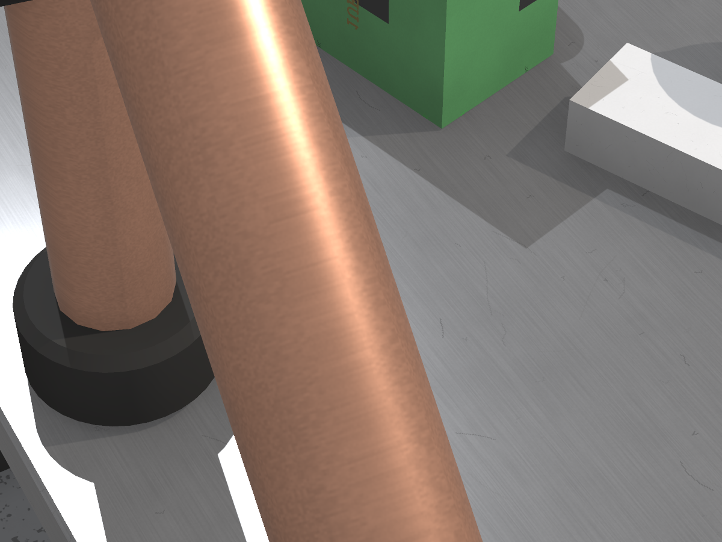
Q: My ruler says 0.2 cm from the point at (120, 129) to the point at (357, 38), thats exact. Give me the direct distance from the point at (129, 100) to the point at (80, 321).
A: approx. 0.248 meters
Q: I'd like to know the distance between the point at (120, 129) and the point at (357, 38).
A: I think there's been a mix-up: it looks like 0.205 meters, not 0.2 cm.
